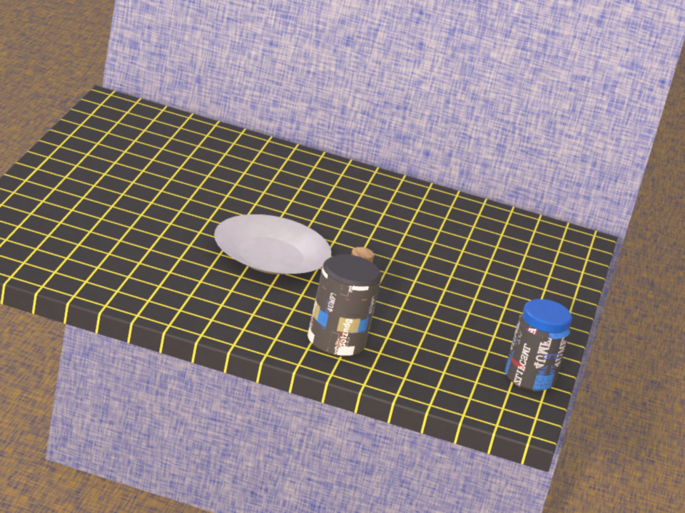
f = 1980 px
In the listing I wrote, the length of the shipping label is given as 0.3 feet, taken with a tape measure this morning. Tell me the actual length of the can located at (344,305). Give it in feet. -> The span of the can located at (344,305) along its longest direction is 0.4 feet.
